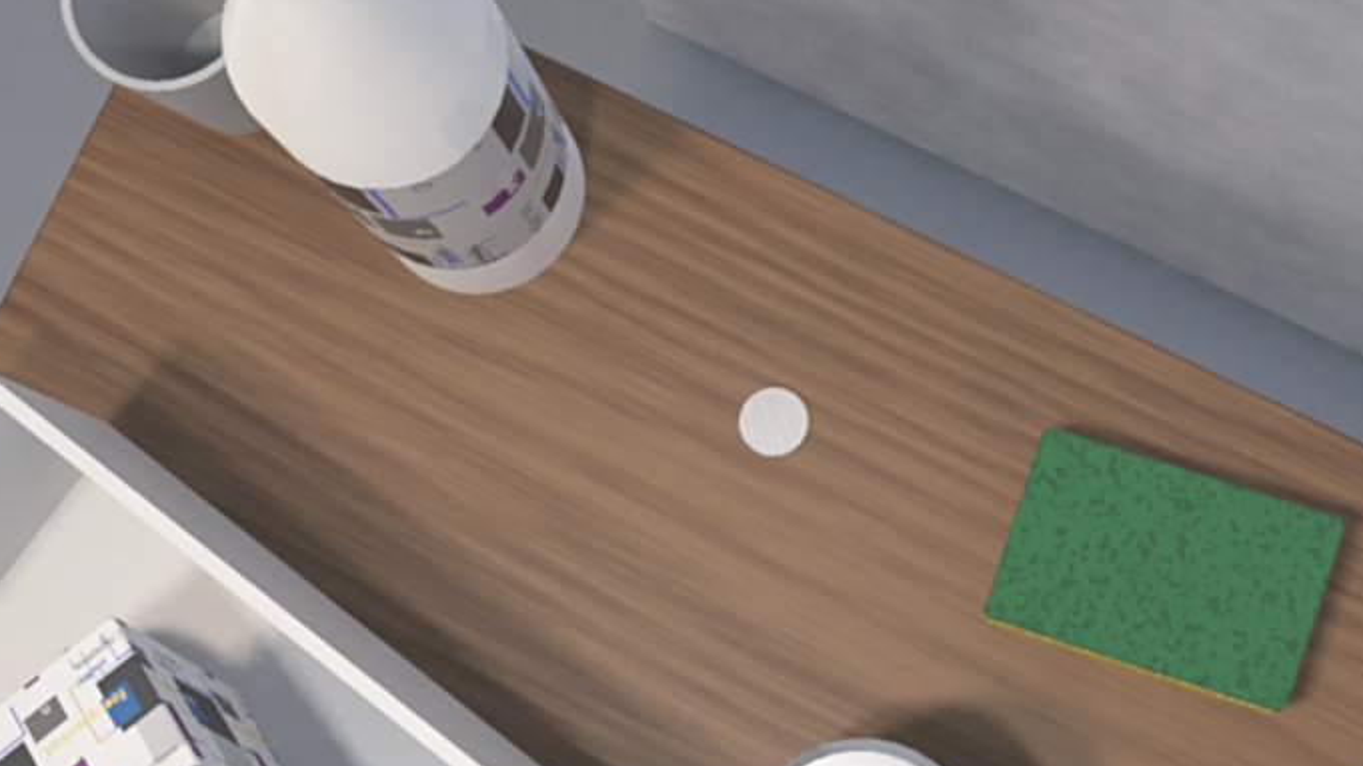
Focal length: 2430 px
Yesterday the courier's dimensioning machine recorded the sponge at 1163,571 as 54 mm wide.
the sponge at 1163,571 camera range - 634 mm
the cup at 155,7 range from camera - 673 mm
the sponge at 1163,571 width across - 54 mm
